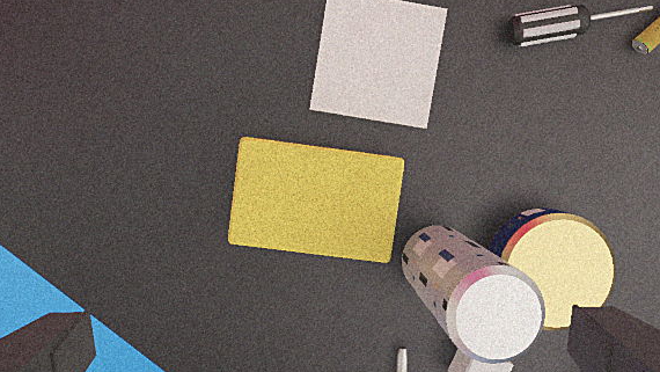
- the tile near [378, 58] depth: 40 cm
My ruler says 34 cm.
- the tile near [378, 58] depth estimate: 34 cm
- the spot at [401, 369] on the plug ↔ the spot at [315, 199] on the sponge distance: 13 cm
